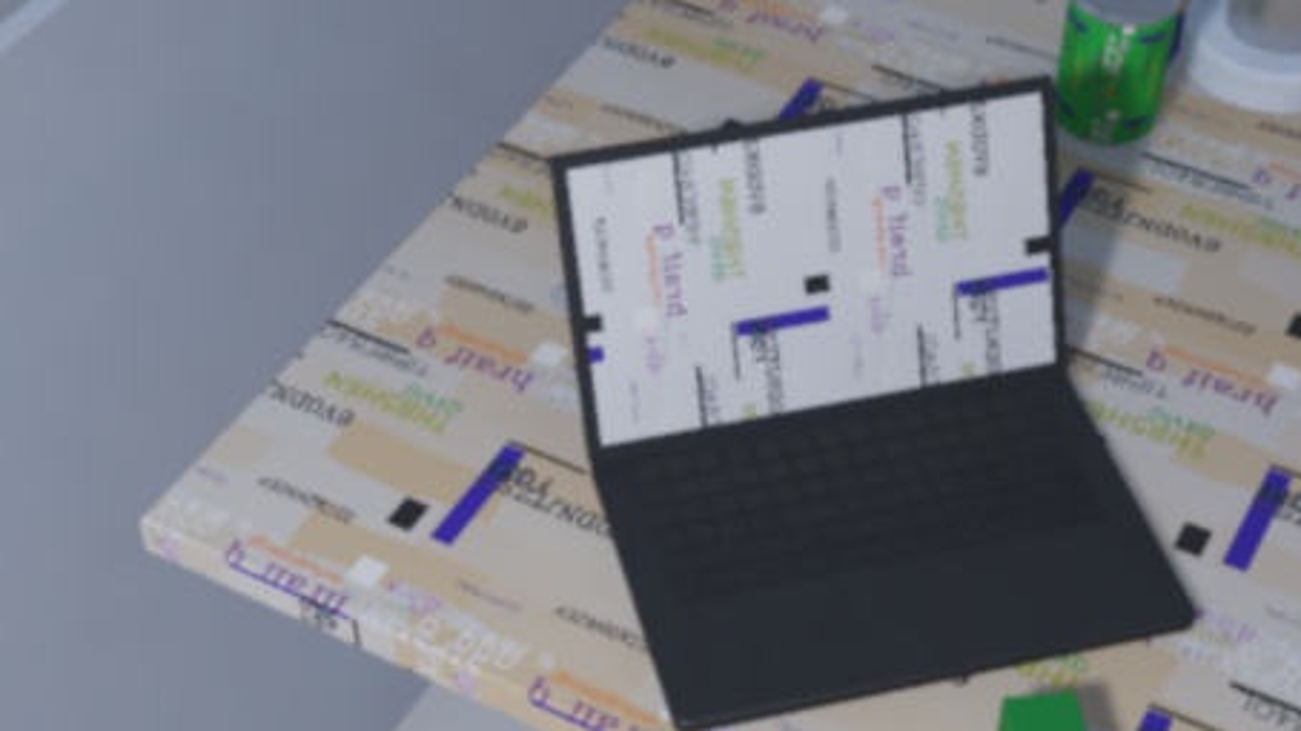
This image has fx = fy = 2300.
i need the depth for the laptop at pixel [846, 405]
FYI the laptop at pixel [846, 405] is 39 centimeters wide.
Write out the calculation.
Real span = 39.0 cm (from the question)
Endpoints: (586, 452), (1065, 352)
Apparent span = sqrt((1065 - 586)^2 + (452 - 352)^2) = 489 px
Depth = focal length * real span / apparent span = 2300 * 39.0 / 489 = 183.4 cm
